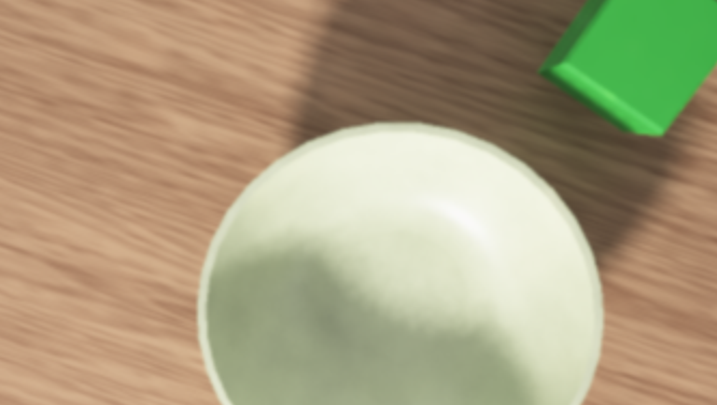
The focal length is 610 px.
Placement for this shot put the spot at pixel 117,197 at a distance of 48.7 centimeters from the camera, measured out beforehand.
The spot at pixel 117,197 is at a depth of 48.7 centimeters.
